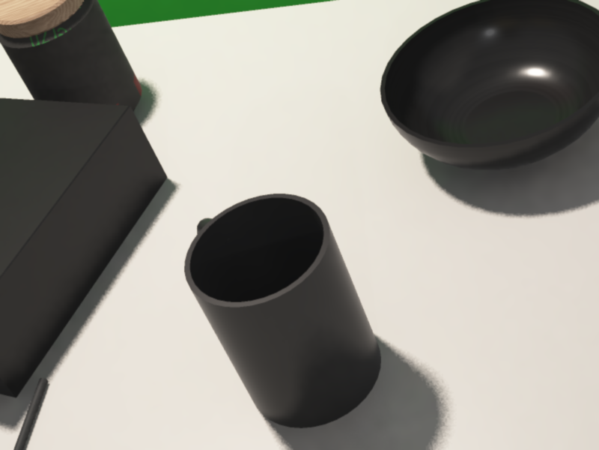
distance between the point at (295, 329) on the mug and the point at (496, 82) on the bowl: 0.278 m
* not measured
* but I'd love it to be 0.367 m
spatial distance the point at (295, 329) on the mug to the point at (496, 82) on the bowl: 0.278 m
